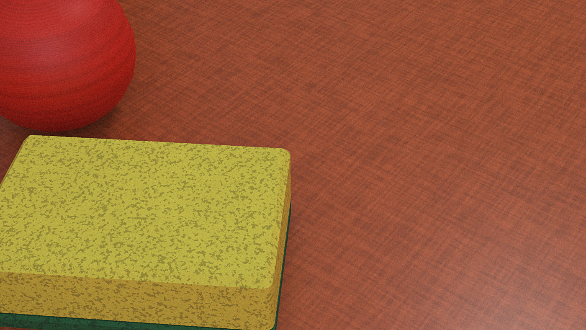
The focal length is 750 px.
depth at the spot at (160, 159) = 23 cm
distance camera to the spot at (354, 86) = 31 cm
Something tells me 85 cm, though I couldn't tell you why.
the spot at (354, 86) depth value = 31 cm
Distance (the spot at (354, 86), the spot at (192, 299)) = 14 cm
